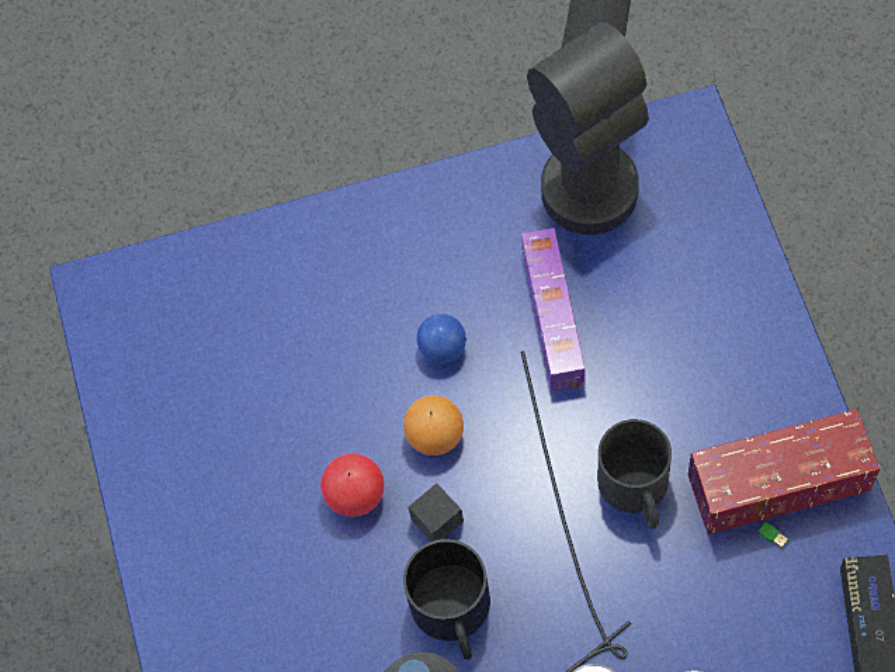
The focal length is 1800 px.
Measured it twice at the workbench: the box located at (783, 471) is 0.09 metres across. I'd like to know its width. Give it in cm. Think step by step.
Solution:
Actual span ≈ 9.0 cm (given)
No estimate is needed, so the answer is 9.0 cm.
